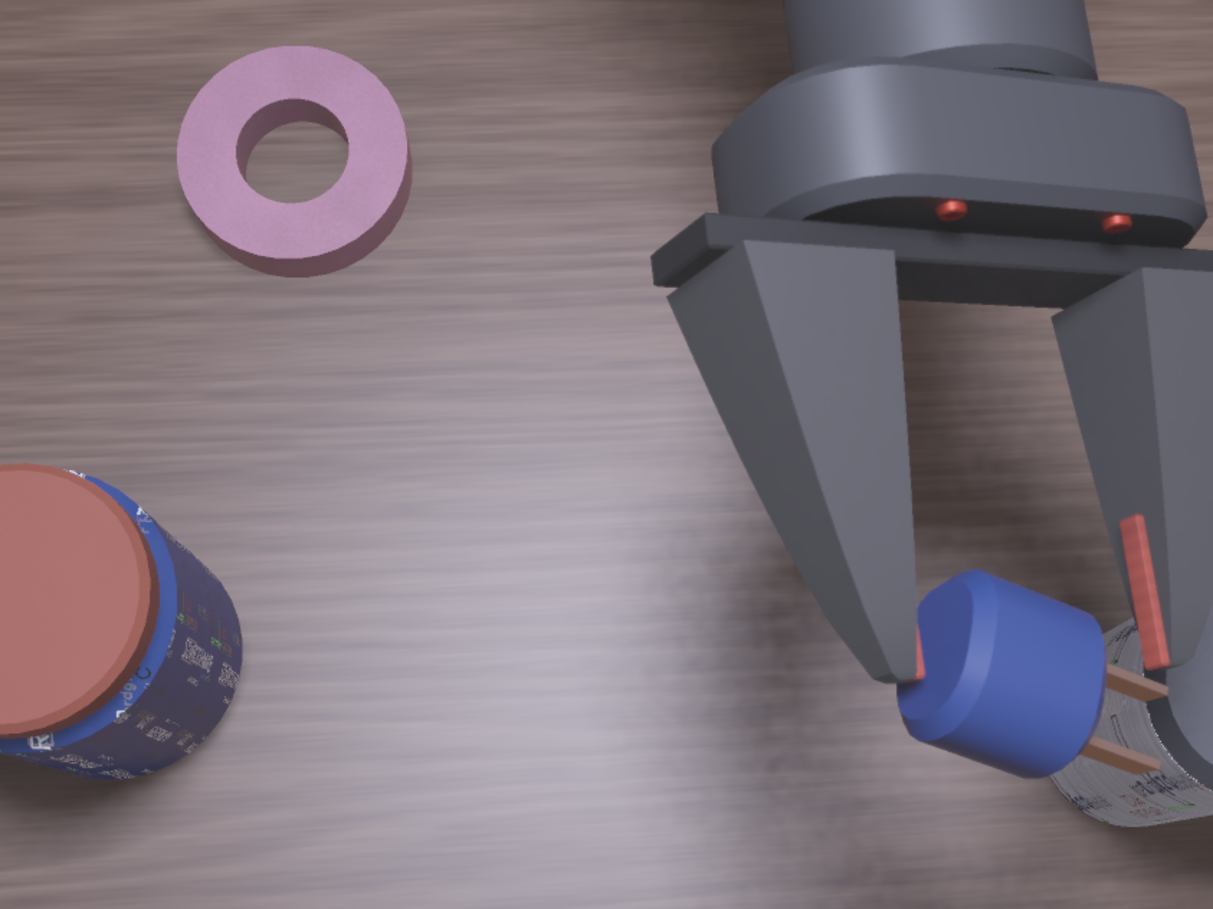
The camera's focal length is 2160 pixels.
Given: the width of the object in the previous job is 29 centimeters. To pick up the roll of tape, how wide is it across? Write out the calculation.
Depth ~ 62.0 cm
Edge pixels: (194, 212), (397, 111)
Span in pixels = sqrt((397 - 194)**2 + (212 - 111)**2) = 227 px
True span = depth * span in pixels / focal length = 62.0 * 227 / 2160 = 6.5 cm
